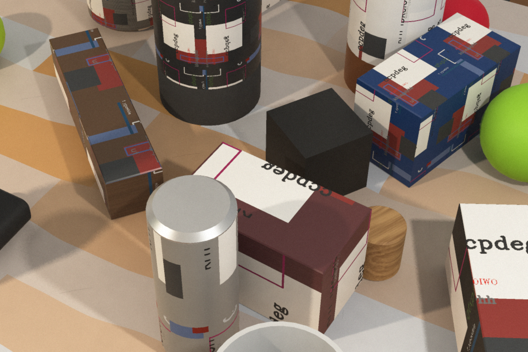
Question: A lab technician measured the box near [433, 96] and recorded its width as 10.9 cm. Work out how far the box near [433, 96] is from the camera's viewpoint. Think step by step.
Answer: Physical size = 10.9 cm, as given
Edges: (371, 142), (506, 38)
Size in the image = sqrt((506 - 371)^2 + (142 - 38)^2) = 170 px
Focal length ≈ 920 px
Distance = focal length * physical size / size in the image = 920 * 10.9 / 170 = 59.0 cm
